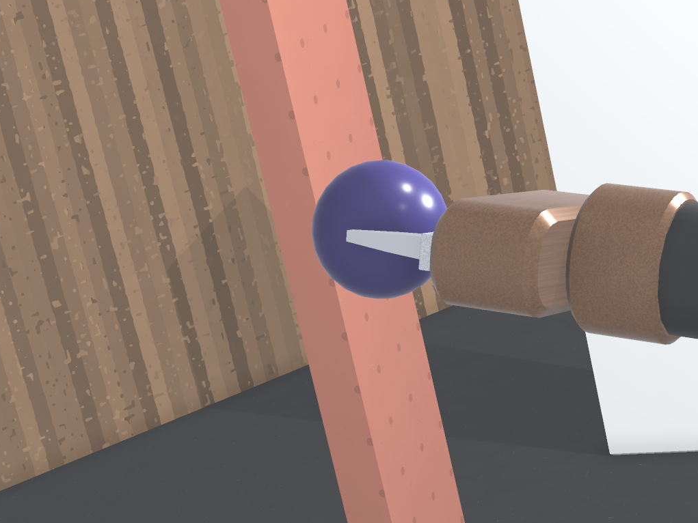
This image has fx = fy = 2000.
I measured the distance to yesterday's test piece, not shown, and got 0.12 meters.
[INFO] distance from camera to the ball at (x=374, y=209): 0.93 meters
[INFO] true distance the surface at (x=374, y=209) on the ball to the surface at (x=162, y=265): 2.55 meters
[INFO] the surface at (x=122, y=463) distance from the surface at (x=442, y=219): 2.55 meters
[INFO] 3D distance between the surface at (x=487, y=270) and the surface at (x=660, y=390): 2.06 meters
